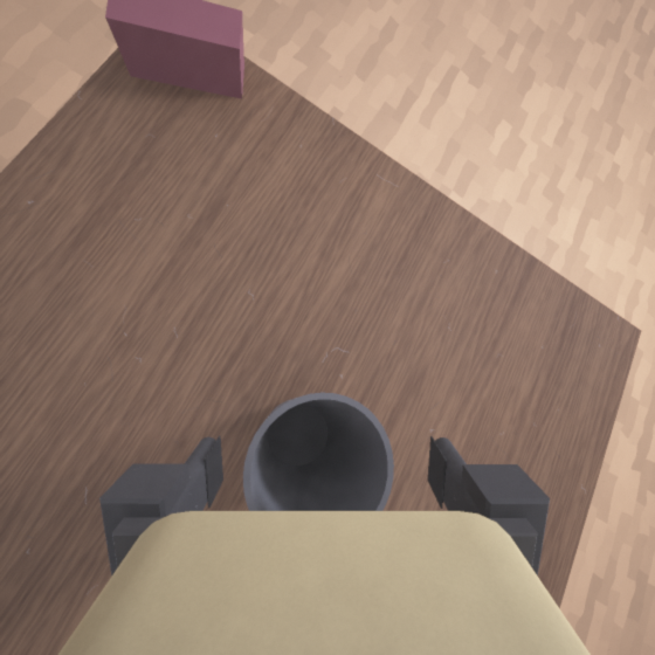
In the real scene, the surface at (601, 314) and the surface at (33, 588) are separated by 47 cm, point to point.
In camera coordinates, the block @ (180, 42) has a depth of 21 cm.
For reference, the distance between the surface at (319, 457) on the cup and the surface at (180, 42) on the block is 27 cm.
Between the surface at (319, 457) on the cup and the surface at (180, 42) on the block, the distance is 27 cm.
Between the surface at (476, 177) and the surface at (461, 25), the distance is 59 cm.
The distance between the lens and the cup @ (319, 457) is 20 cm.
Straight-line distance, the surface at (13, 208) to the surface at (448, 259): 29 cm.
